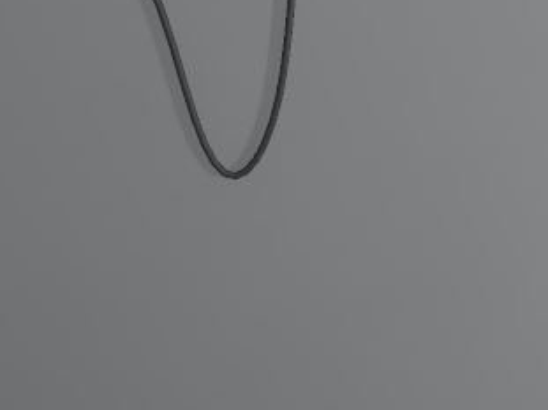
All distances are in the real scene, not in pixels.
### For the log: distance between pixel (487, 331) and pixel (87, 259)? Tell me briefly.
It's about 199 millimetres.

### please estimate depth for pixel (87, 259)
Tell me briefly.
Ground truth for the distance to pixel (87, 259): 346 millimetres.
That's given as 346 millimetres.

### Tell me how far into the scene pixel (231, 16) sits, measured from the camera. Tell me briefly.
307 millimetres from the camera.

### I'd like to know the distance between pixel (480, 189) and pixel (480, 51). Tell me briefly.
62 millimetres

